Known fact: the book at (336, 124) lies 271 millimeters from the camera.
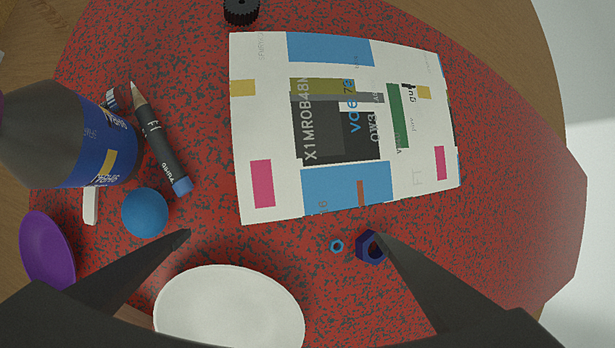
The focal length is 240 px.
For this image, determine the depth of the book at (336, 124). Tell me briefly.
It's 271 millimeters away.

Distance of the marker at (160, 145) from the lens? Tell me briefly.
242 millimeters from the camera.

